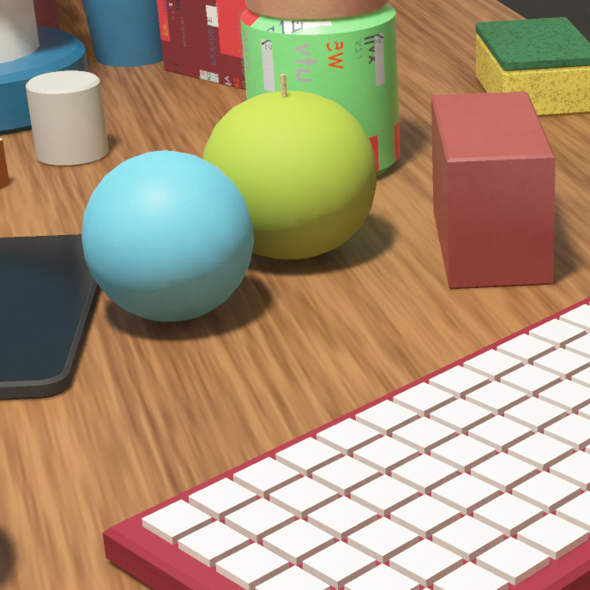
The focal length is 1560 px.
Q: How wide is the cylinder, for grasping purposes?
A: Roughly 1.6 inches.
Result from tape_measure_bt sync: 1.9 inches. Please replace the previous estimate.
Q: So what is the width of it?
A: 1.9 inches.
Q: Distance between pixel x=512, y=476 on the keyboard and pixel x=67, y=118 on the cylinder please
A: Roughly 20.6 inches.
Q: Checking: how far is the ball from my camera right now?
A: Roughly 30.2 inches.
